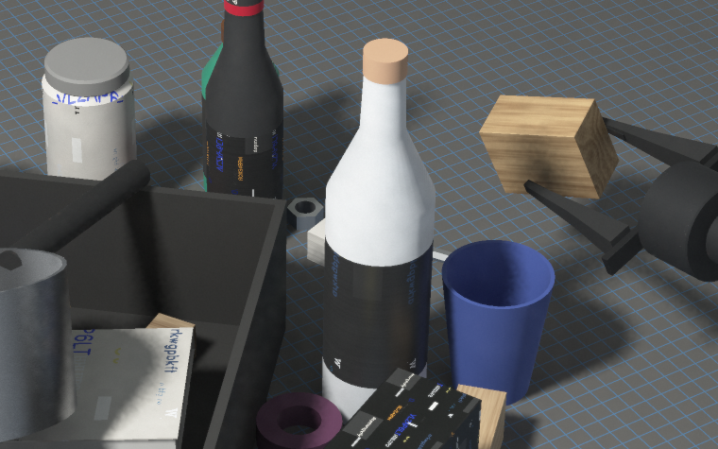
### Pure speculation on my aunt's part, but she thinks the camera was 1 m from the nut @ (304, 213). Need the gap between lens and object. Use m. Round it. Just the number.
2

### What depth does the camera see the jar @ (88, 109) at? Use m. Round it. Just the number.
1.9

